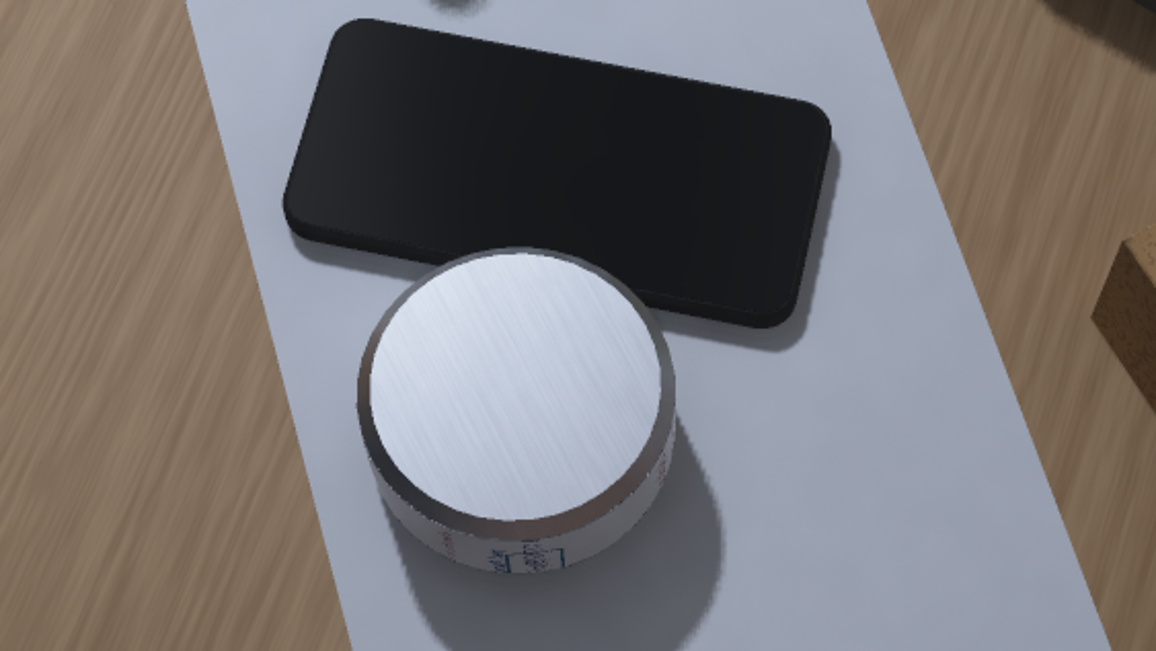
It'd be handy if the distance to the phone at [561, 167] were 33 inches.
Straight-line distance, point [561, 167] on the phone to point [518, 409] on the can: 4 inches.
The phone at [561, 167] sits 27 inches from the camera.
